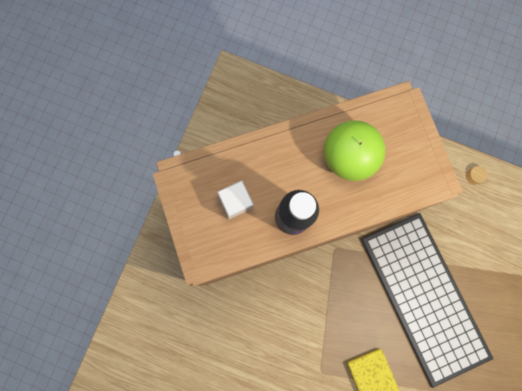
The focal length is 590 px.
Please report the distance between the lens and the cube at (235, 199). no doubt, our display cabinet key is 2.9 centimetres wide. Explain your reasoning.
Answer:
Real span ≈ 3.8 cm
Edges: (222, 205), (248, 193)
Apparent span = √((248 − 222)² + (205 − 193)²) = 29 px
Distance = focal length × real span / apparent span = 590 × 3.8 / 29 = 77.3 cm
